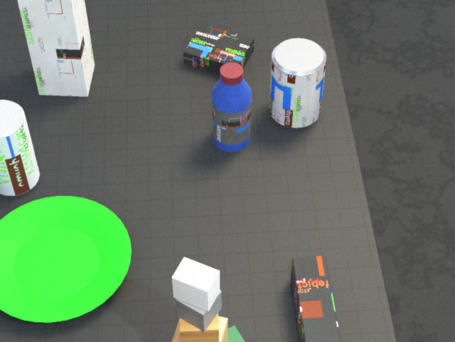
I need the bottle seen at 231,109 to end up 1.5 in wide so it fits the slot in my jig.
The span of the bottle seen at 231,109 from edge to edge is 2 in.
